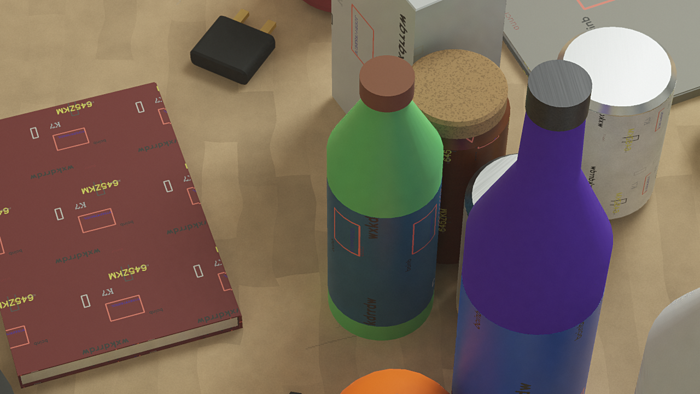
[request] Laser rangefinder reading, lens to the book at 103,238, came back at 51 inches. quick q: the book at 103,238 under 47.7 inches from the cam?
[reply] No
